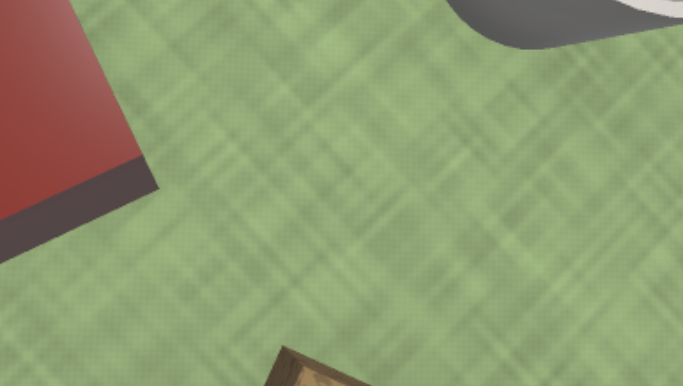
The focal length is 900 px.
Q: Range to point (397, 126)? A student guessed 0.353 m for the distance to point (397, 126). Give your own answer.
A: 0.237 m.
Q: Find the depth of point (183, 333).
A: 0.225 m.
